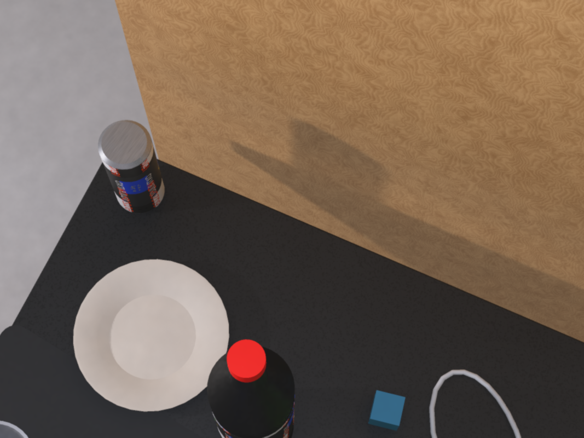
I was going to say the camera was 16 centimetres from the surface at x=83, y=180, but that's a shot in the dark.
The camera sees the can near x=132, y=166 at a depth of 110.9 centimetres.
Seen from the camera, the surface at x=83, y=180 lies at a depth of 199.8 centimetres.
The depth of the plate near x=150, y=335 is 118.2 centimetres.
